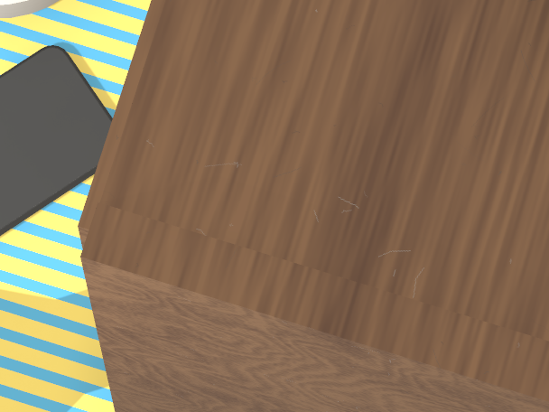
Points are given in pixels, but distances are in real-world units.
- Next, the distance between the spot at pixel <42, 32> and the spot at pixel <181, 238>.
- Roughly 63.3 cm.
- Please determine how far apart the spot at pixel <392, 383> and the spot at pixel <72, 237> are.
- Roughly 56.1 cm.
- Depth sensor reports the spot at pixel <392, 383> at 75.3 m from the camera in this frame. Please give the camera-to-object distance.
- Roughly 75.3 cm. The 75.3 m figure must have the wrong number or unit.
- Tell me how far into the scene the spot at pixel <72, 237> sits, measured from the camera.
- Roughly 129.4 cm.
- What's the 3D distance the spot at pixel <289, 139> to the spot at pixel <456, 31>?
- Roughly 5.9 cm.
